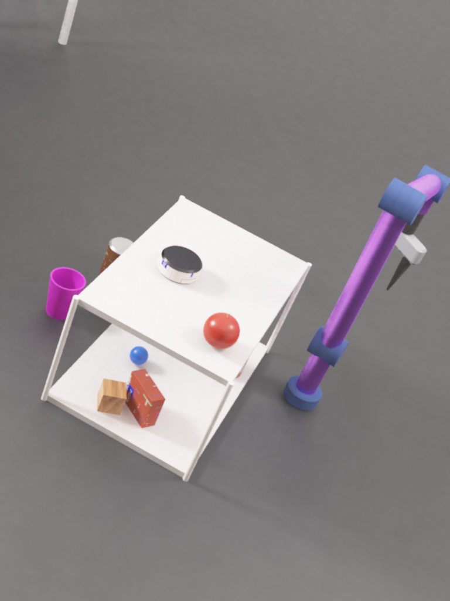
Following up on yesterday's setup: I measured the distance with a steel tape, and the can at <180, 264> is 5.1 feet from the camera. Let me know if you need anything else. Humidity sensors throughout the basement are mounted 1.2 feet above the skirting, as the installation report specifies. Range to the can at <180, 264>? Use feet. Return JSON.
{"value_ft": 5.1}

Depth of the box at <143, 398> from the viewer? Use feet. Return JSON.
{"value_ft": 5.1}

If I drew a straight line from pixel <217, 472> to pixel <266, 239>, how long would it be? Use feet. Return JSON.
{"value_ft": 2.6}

